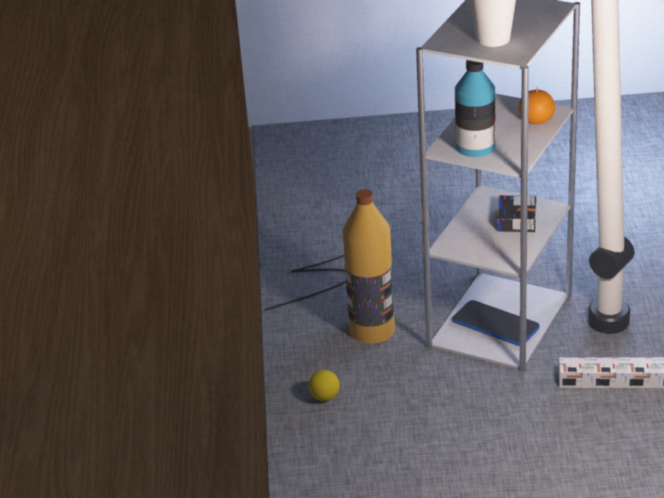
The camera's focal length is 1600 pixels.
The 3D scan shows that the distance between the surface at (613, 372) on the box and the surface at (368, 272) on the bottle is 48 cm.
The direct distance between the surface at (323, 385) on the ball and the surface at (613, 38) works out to 80 cm.
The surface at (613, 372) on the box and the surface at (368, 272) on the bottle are 48 cm apart.
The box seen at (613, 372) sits 288 cm from the camera.
